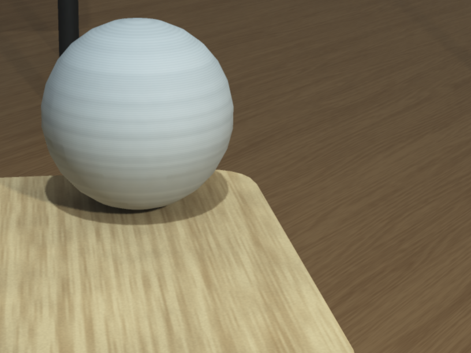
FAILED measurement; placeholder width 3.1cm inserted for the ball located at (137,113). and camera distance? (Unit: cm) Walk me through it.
Physical size ≈ 6.4 cm
Edge pixels: (41, 113), (232, 113)
Apparent size = 232 - 41 = 191 px
Focal length ≈ 1050 px
Depth = focal length × physical size / apparent size = 1050 × 6.4 / 191 = 35.2 cm
